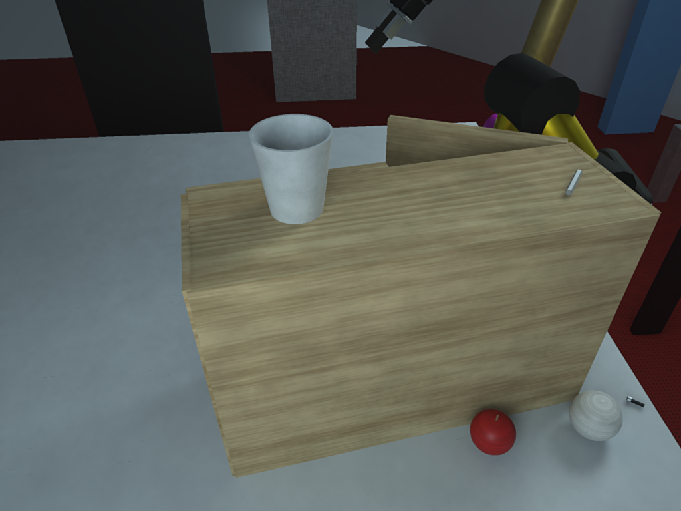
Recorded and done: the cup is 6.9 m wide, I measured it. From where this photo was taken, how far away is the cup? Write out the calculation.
6.9 m can't be right, so I'll go by the picture.
Physical size ≈ 6.9 cm
Opposite edges: (259, 169), (328, 169)
Size in the image = 328 − 259 = 69 px
Focal length ≈ 520 px
Depth = focal length × physical size / size in the image = 520 × 6.9 / 69 = 52.0 cm
